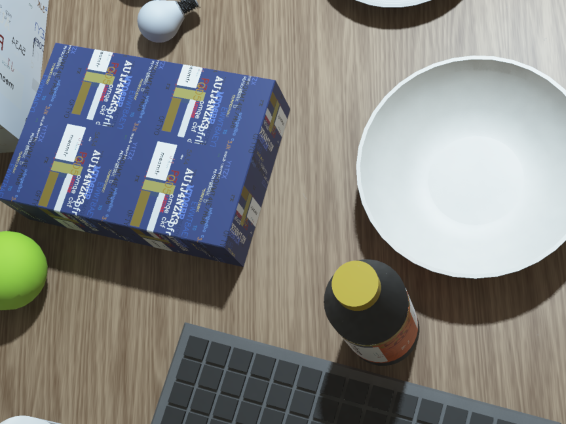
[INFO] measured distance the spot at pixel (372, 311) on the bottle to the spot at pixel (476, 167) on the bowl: 20.3cm.
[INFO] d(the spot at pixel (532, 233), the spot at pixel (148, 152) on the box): 31.1cm.
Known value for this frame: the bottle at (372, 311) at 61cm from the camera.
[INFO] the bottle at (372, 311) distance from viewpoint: 61cm.
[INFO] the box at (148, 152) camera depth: 76.4cm.
